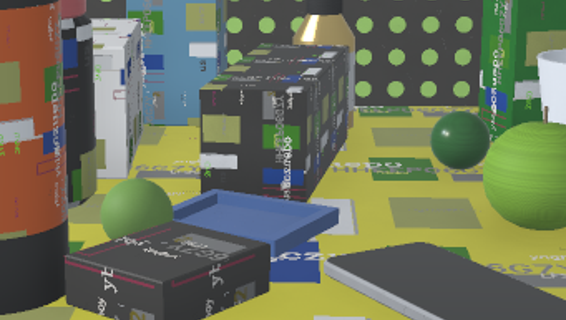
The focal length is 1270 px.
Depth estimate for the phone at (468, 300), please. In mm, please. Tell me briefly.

Roughly 644 mm.

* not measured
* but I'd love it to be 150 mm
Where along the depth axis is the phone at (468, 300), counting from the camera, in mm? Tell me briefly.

Maybe 644 mm.

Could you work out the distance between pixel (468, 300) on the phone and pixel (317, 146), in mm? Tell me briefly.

approx 264 mm

